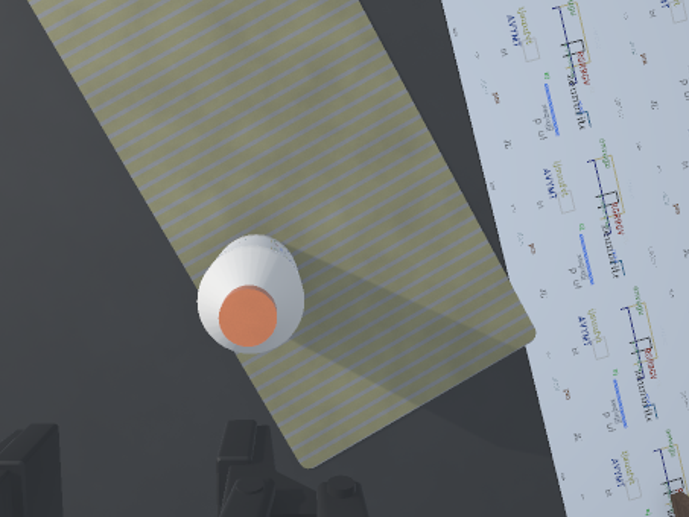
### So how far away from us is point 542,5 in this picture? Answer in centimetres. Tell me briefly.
Point 542,5 sits about 134.6 centimeters away.

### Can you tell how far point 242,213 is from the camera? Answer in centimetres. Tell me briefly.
I'd estimate 44.9 centimeters.

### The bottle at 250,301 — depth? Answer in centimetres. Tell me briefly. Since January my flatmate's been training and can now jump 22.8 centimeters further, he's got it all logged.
30.5 centimeters, roughly.

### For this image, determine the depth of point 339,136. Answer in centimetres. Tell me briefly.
Close to 45.1 centimeters.

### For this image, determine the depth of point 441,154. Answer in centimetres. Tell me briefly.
It's about 46.5 centimeters away.

